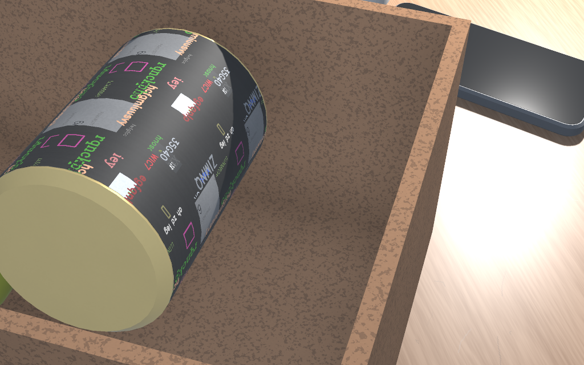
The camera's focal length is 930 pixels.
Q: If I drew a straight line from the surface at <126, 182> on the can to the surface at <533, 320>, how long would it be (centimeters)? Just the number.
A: 20.4
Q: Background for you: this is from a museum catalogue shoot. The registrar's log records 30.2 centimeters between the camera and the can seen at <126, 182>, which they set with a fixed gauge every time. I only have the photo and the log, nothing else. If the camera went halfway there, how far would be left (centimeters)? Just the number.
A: 15.1
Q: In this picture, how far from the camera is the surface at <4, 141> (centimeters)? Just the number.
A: 48.1
